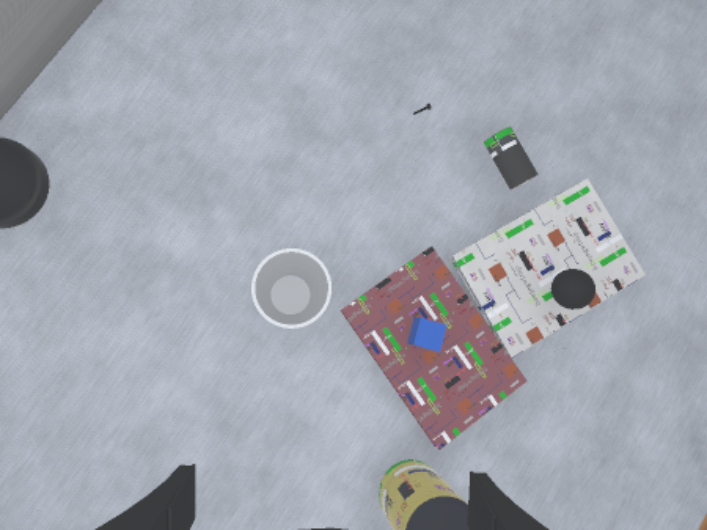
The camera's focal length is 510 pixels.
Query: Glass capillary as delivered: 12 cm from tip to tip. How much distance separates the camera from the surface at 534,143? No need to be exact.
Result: 60 cm
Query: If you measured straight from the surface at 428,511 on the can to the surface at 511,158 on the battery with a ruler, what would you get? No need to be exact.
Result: 36 cm
